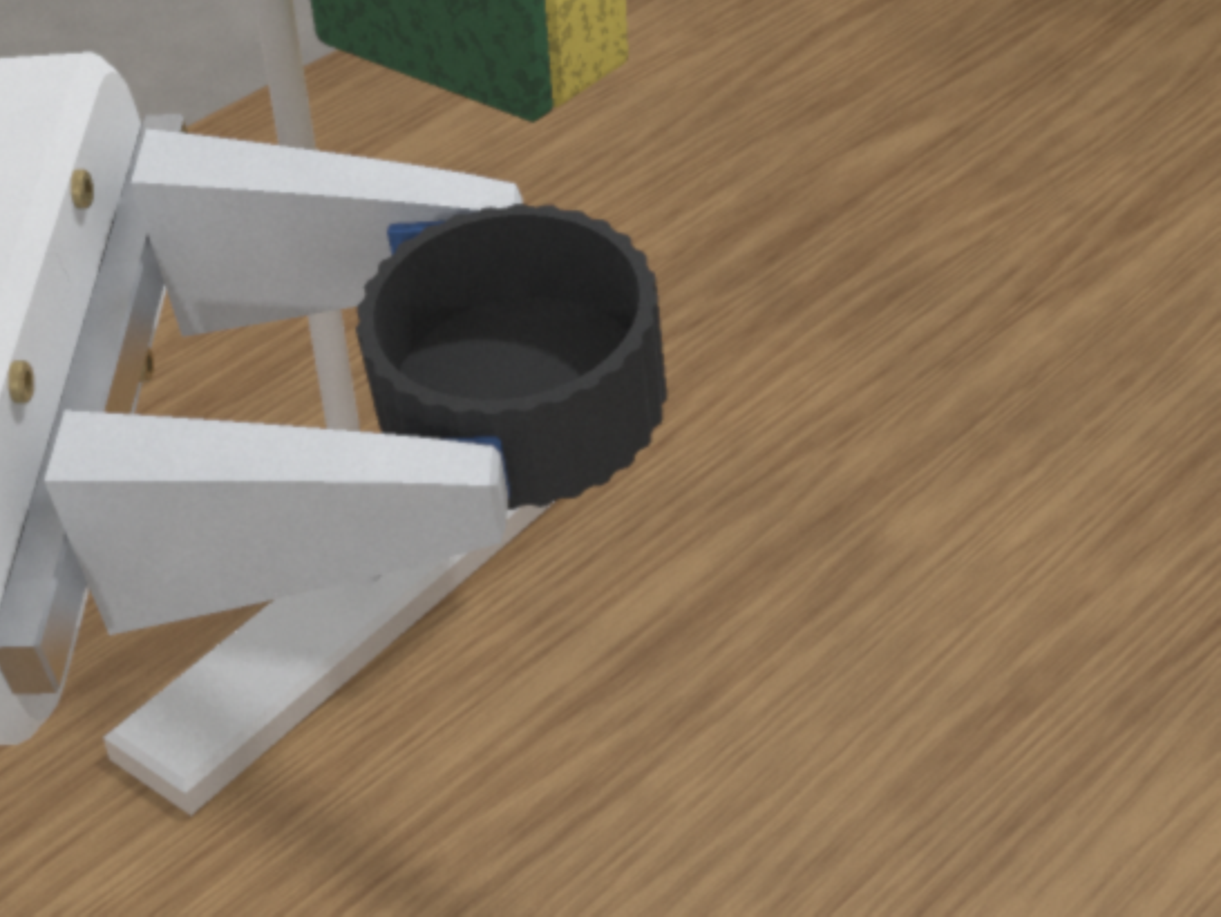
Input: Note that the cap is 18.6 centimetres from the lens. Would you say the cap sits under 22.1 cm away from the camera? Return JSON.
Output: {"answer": true}
